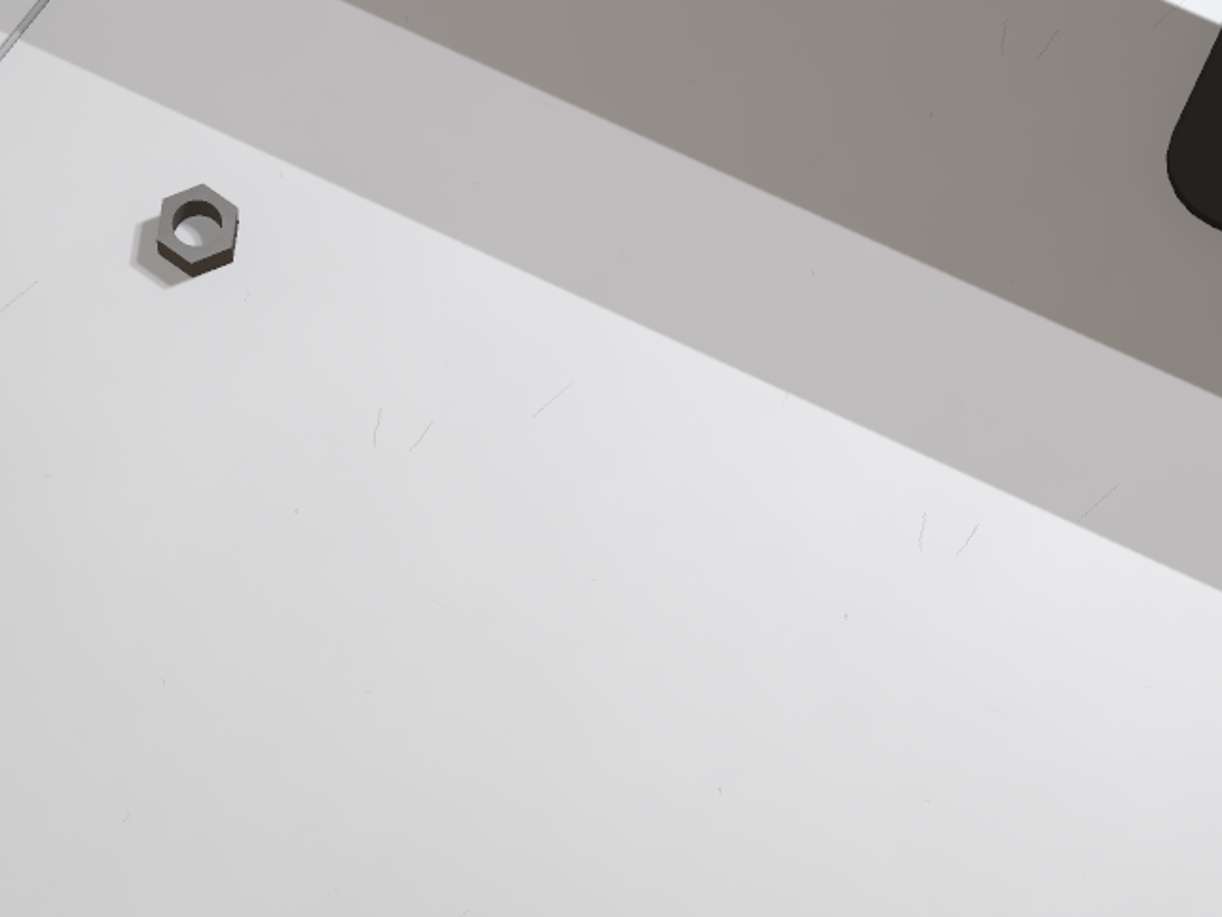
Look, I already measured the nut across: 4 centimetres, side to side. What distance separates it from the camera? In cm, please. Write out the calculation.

Real size = 4.0 cm (your figure)
Opposite edges: (160, 225), (235, 237)
Size in the image = sqrt((235 - 160)^2 + (237 - 225)^2) = 76 px
Focal length: about 4480 px
Distance = focal length * real size / size in the image = 4480 * 4.0 / 76 = 235.8 cm
